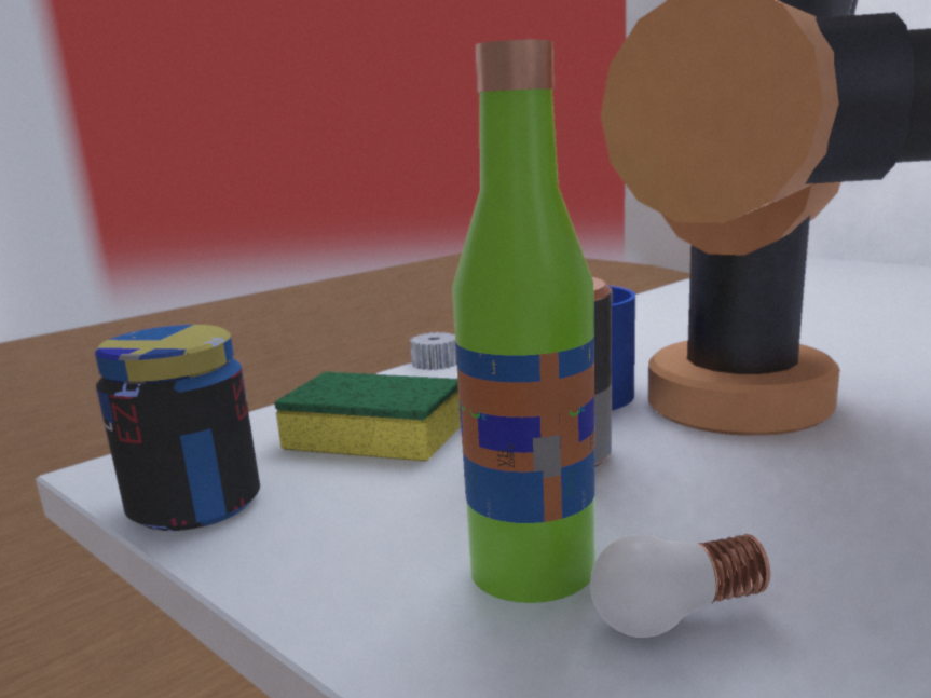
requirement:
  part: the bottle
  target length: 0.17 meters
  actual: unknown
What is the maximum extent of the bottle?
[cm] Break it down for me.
Depth ≈ 33.1 cm
Endpoints: (515, 40), (532, 603)
Span in the image = √((532 - 515)² + (603 - 40)²) = 563 px
Focal length ≈ 810 px
True span = depth × span in the image / focal length = 33.1 × 563 / 810 = 23.0 cm
